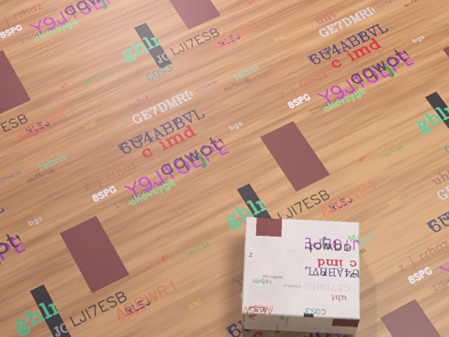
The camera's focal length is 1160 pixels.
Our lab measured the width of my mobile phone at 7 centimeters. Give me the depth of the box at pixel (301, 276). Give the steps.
Actual size ≈ 7.9 cm
Edge pixels: (243, 273), (358, 278)
Size in the image = √((358 − 243)² + (278 − 273)²) = 115 px
Depth = focal length × actual size / size in the image = 1160 × 7.9 / 115 = 79.7 cm
